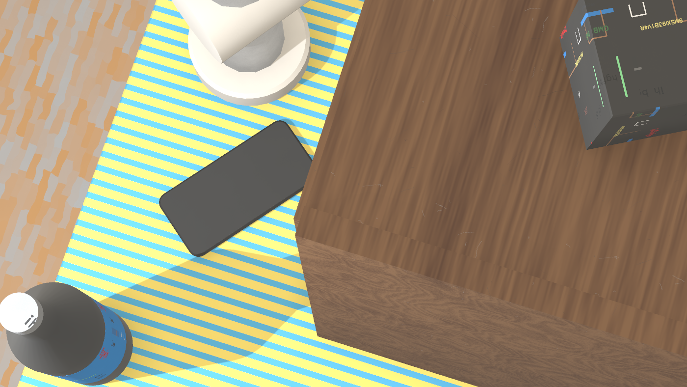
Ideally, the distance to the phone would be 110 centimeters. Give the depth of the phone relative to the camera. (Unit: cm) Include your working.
True size: about 7.4 cm
Edge pixels: (219, 157), (259, 218)
Apparent size = sqrt((259 - 219)^2 + (218 - 157)^2) = 73 px
Focal length: about 1310 px
Distance from the camera = focal length * true size / apparent size = 1310 * 7.4 / 73 = 132.8 cm
